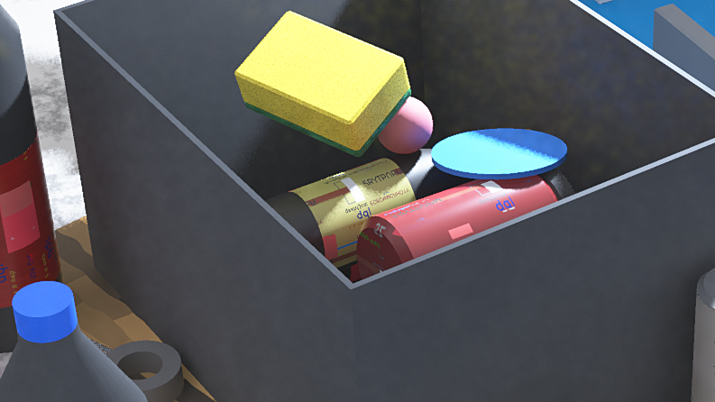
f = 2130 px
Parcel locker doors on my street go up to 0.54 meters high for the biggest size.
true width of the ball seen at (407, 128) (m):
0.04
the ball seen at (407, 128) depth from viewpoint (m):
1.46
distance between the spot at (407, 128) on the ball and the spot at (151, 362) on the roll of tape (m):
0.25
